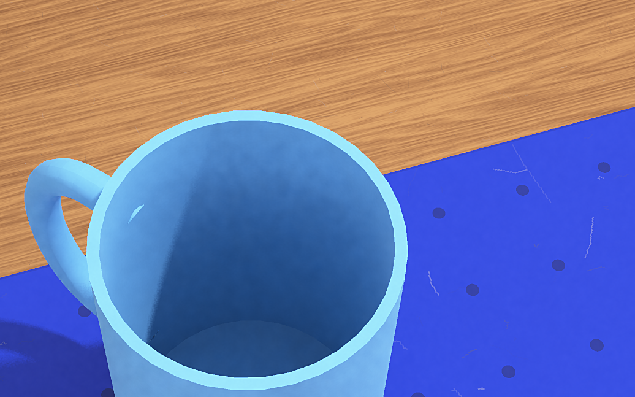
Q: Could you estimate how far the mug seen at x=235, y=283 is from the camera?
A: approximately 16.8 in
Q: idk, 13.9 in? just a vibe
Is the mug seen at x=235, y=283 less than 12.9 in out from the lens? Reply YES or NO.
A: NO
